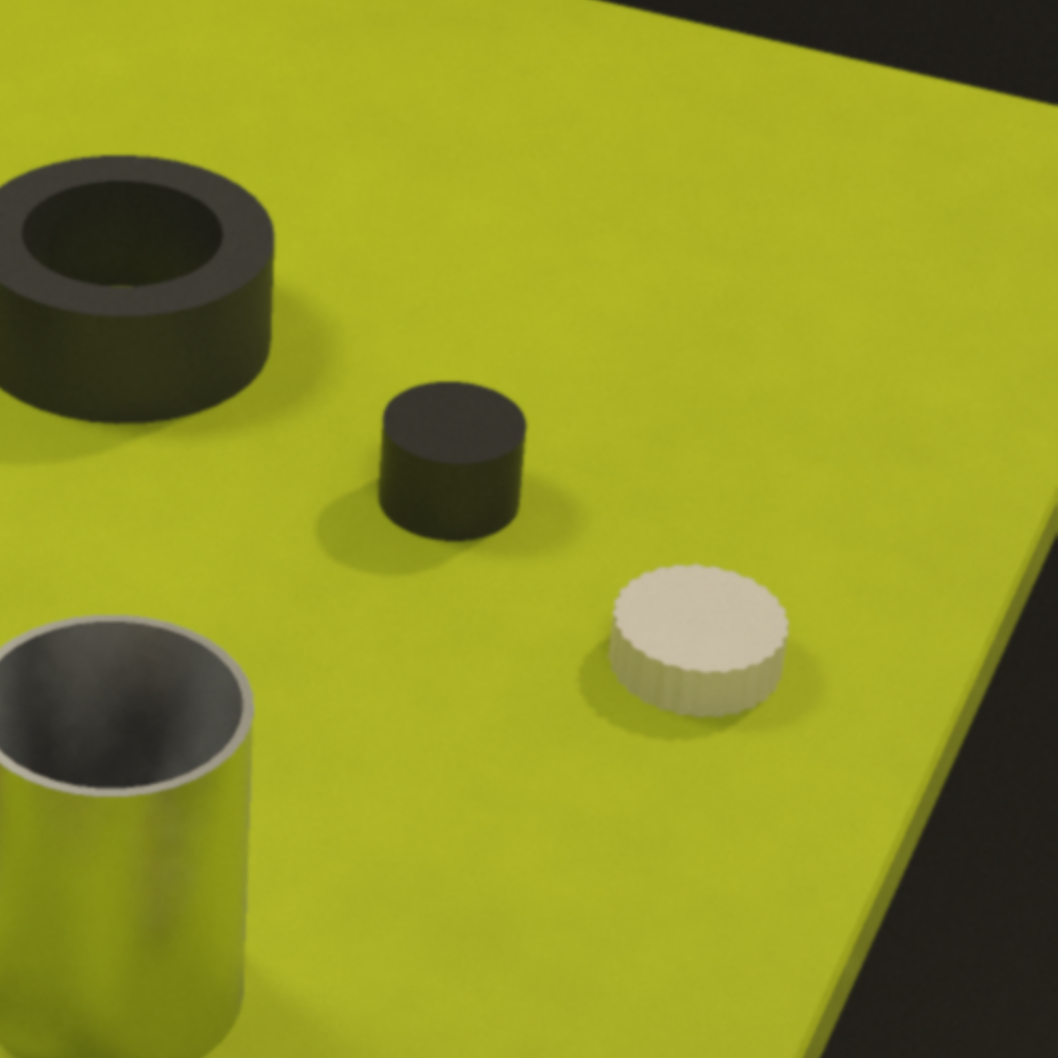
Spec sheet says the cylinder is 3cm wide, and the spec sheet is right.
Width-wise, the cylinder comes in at 3cm.
